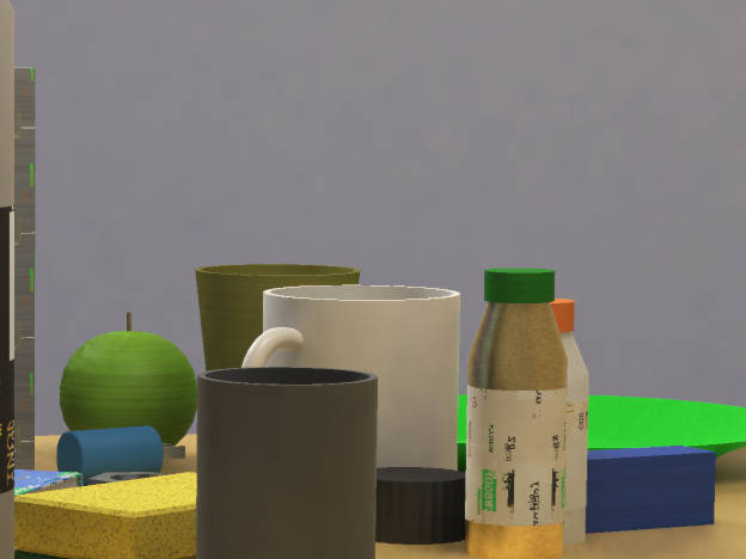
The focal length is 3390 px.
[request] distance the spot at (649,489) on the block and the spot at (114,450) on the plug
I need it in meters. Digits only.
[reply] 0.28
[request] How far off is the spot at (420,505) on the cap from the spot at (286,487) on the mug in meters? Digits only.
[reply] 0.19
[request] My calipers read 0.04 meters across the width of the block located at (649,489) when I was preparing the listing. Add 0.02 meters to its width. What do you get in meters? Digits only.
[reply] 0.06
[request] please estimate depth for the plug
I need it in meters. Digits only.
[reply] 1.81
